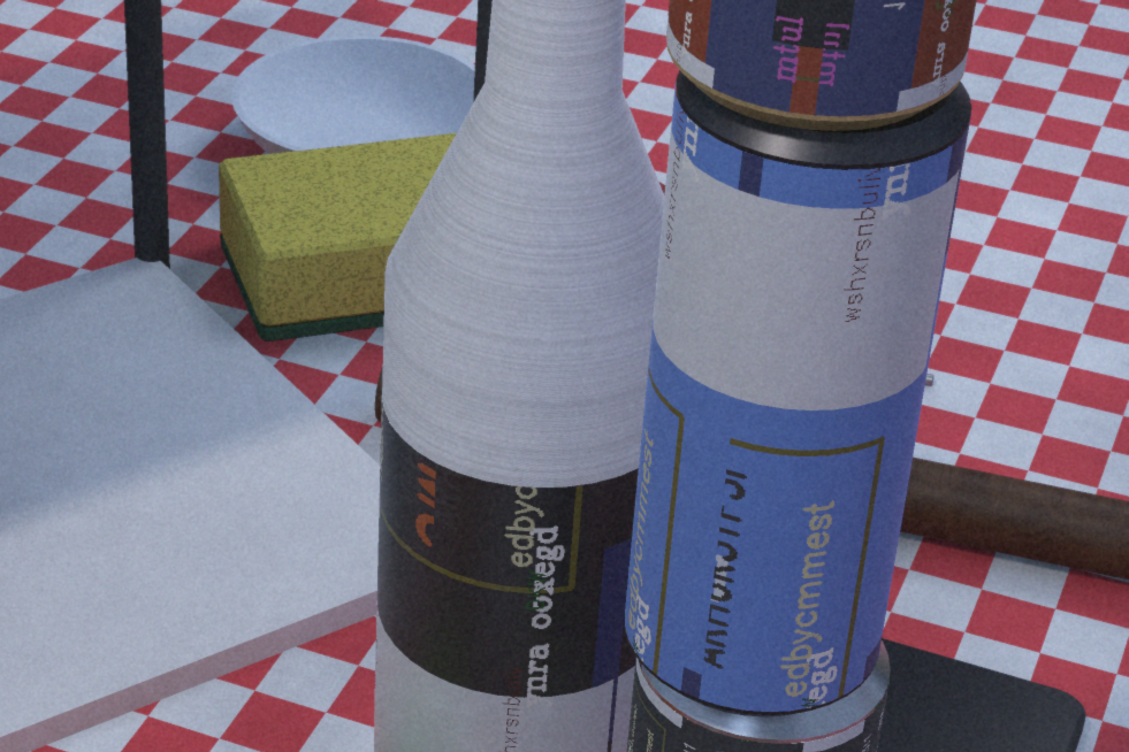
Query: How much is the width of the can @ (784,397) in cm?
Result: The true width of the can @ (784,397) is 5.2 cm.
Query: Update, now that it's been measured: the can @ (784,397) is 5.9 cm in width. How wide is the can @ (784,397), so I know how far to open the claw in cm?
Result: For the can @ (784,397), the width is 5.9 cm.
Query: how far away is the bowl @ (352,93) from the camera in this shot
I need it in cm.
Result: The distance between the lens and the bowl @ (352,93) is 122.6 cm.
